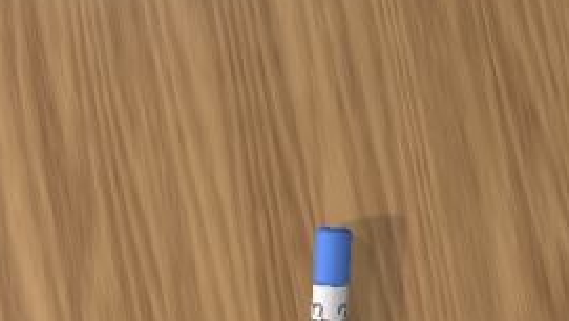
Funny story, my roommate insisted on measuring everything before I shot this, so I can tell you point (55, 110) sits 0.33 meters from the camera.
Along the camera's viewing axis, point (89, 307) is 0.323 meters out.
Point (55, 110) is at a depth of 0.33 meters.
